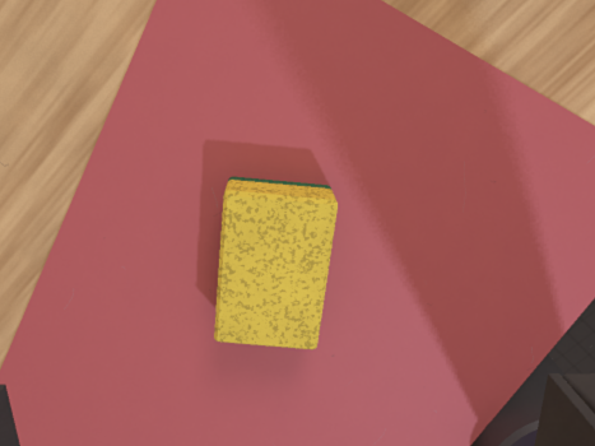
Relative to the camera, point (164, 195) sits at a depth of 263 mm.
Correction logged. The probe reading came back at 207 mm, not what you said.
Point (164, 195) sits 207 mm from the camera.
